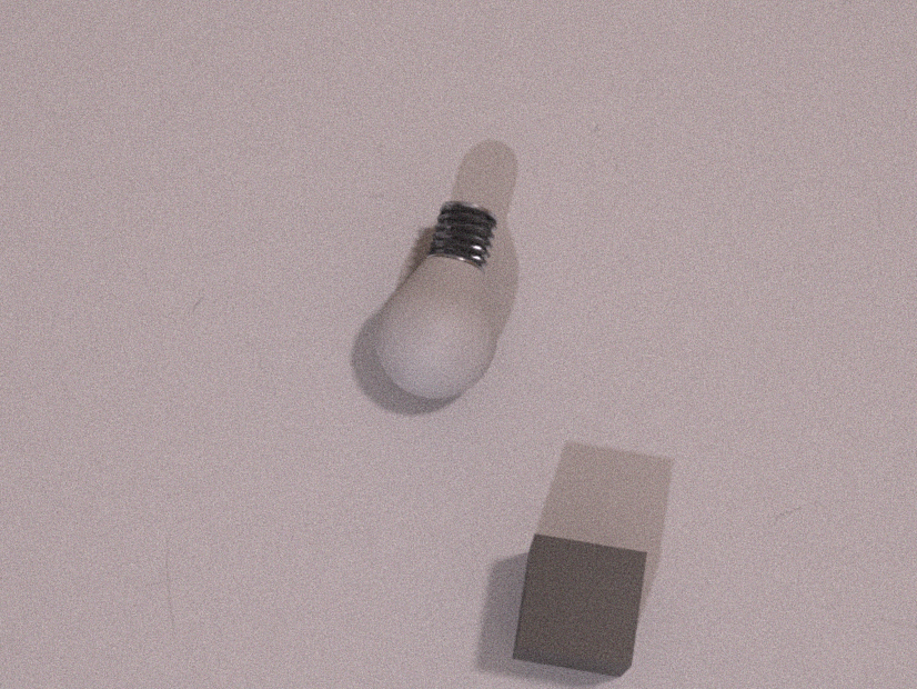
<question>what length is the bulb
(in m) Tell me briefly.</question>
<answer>That's around 0.05m.</answer>
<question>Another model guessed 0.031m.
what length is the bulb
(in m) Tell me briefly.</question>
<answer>It's 0.05m long.</answer>
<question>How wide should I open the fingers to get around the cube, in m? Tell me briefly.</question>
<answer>Somewhere near 0.029m.</answer>
